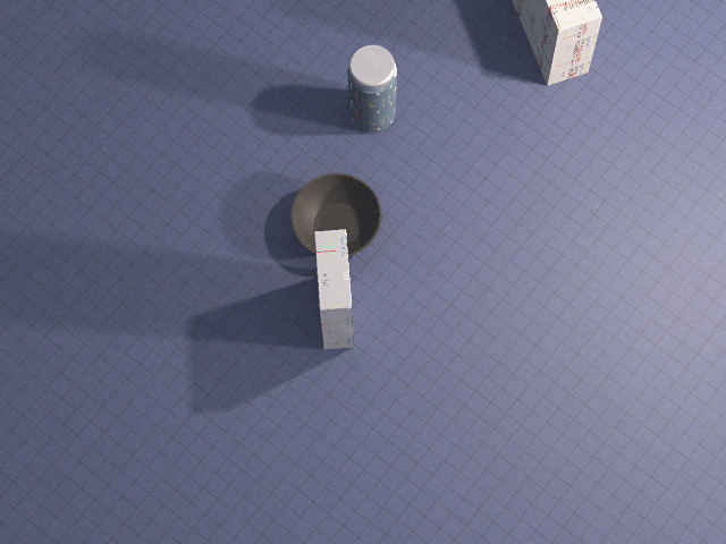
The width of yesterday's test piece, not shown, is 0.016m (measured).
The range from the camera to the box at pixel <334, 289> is 2.14m.
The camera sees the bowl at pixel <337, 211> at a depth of 2.35m.
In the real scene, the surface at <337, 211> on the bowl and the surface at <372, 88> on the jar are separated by 0.18m, point to point.
